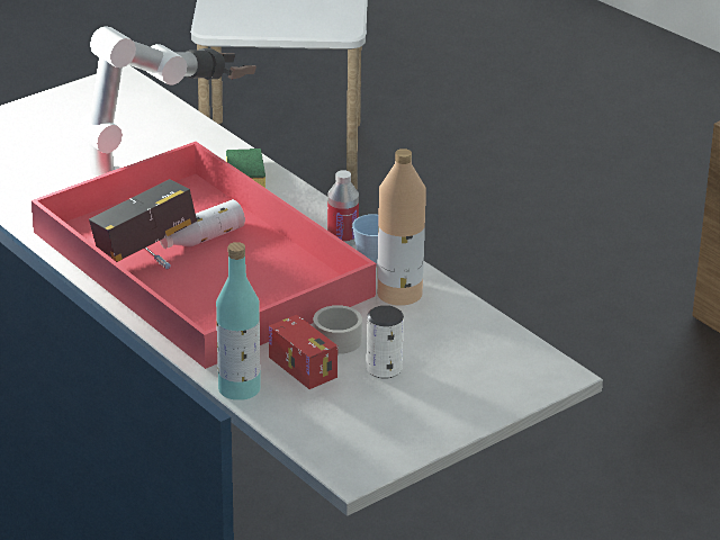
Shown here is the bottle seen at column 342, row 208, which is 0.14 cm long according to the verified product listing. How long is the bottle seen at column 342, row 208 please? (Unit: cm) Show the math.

0.14 cm can't be right, so I'll go by the picture.
Distance ≈ 436.6 cm
Edge pixels: (343, 171), (343, 240)
Size in pixels = 240 - 171 = 69 px
Focal length ≈ 2210 px
Actual size = distance × size in pixels / focal length = 436.6 × 69 / 2210 = 13.6 cm
